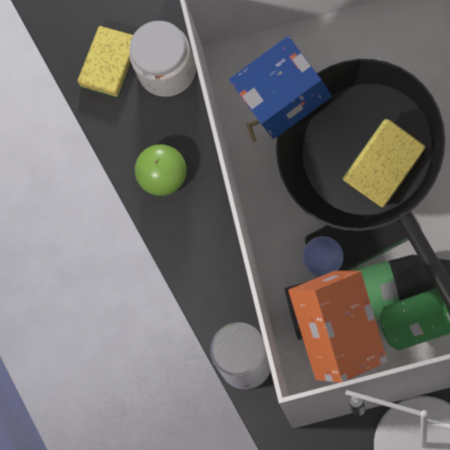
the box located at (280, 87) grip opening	10 cm
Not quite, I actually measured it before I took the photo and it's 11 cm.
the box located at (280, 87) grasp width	11 cm
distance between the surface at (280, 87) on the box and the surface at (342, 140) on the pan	16 cm
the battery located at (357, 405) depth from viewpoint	205 cm
